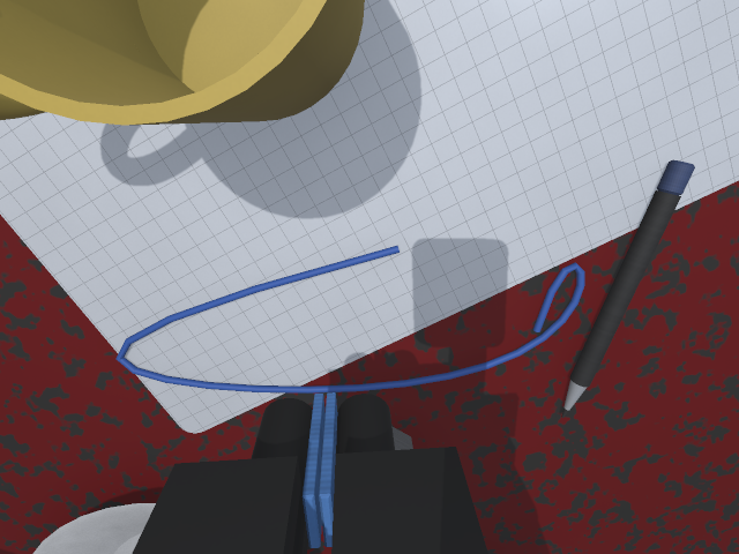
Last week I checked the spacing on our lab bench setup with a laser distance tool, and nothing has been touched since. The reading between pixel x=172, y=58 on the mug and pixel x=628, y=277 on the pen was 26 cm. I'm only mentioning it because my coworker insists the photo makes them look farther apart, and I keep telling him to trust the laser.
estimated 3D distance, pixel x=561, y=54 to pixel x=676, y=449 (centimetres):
27
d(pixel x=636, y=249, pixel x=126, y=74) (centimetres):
25
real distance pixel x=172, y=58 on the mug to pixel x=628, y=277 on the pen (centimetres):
26
